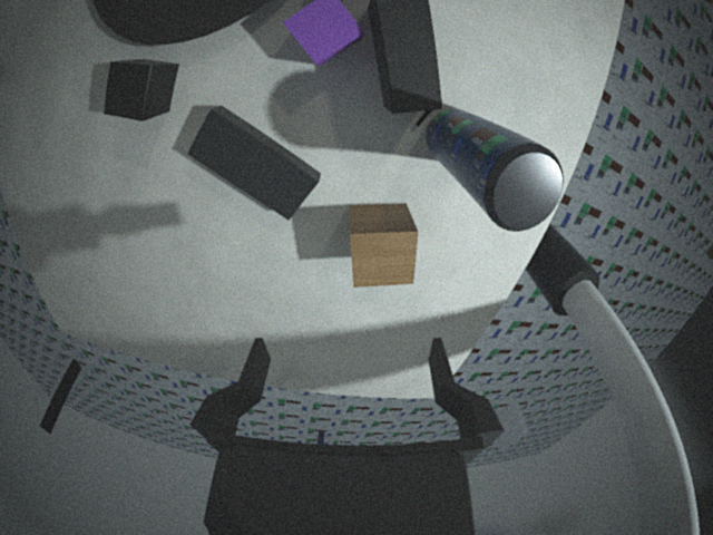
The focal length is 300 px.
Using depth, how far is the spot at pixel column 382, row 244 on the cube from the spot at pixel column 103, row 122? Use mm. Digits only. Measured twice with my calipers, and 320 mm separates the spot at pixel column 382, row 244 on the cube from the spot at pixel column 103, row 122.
320
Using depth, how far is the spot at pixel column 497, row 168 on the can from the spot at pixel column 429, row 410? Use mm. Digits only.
2606
